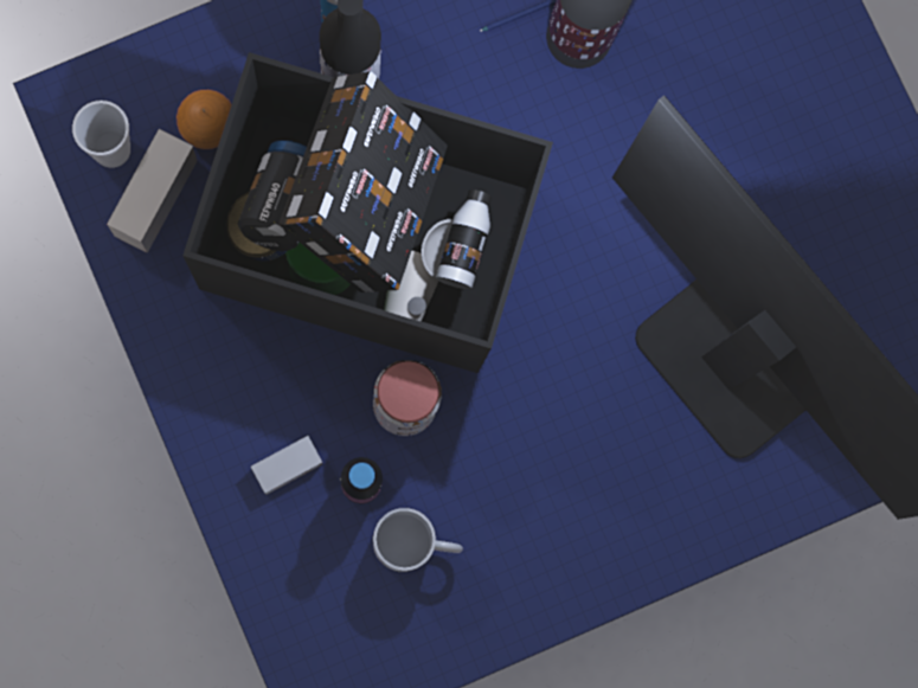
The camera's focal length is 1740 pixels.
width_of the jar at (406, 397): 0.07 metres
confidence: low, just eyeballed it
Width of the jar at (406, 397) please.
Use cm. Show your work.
Distance from the camera ≈ 211.1 cm
Edges: (373, 397), (440, 397)
Size in pixels = 440 - 373 = 67 px
Physical size = distance from the camera × size in pixels / focal length = 211.1 × 67 / 1740 = 8.1 cm
